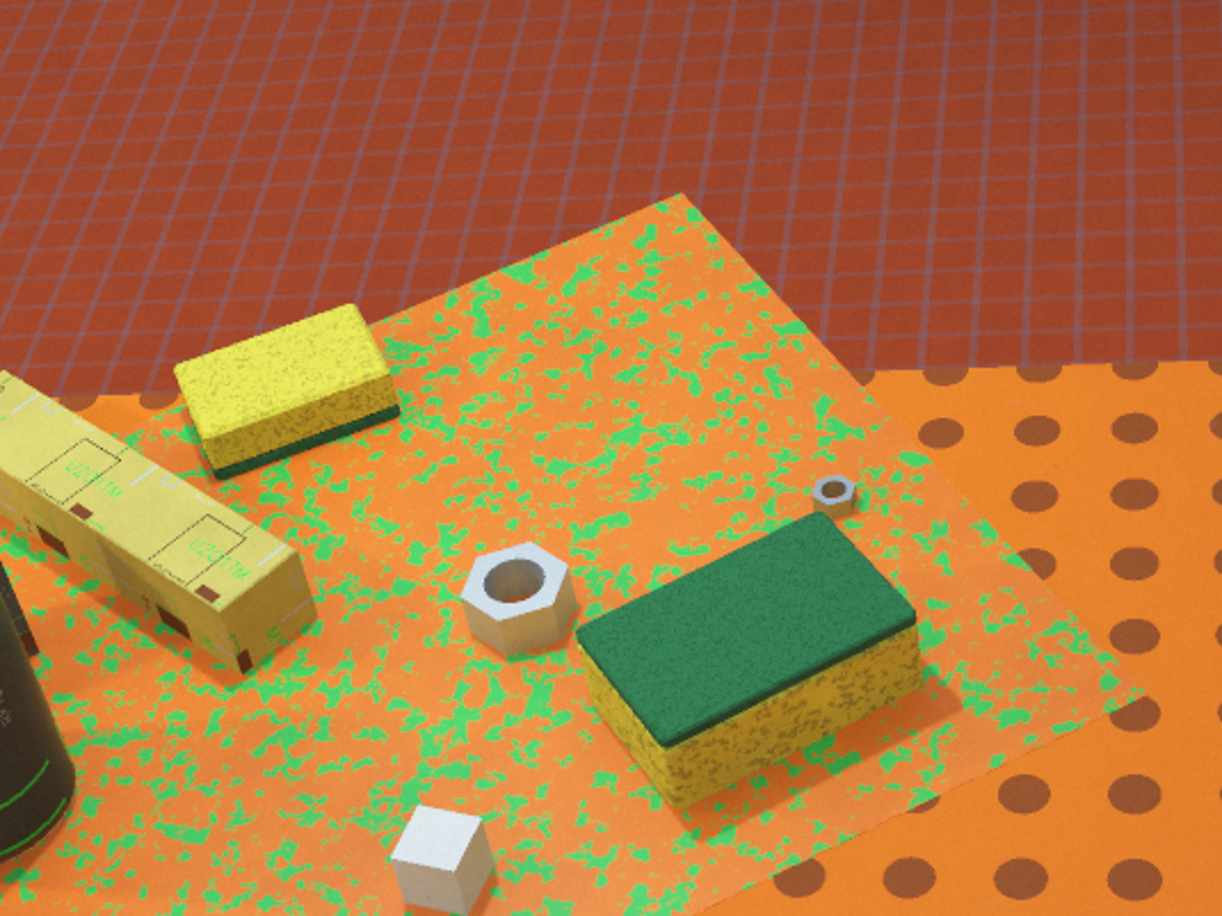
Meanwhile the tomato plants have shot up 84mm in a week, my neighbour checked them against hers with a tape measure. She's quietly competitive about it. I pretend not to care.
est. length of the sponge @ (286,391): 85mm
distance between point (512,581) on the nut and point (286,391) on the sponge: 151mm
